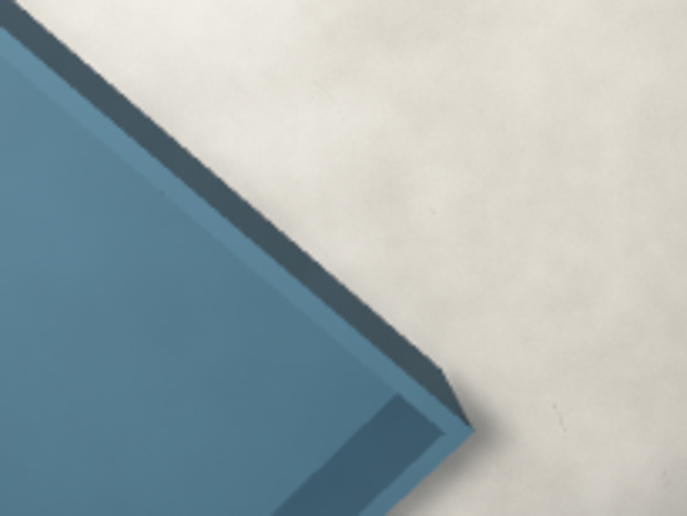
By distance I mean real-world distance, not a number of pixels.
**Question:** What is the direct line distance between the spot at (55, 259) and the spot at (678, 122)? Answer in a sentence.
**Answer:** That's roughly 21.6 cm.

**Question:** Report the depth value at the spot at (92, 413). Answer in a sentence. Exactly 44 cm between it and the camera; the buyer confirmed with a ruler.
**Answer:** The camera is 44 cm from the spot at (92, 413).

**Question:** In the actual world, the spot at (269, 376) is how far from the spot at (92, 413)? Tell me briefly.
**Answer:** Straight line: 6.2 cm.

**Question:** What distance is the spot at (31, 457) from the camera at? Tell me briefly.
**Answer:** 44.2 cm.

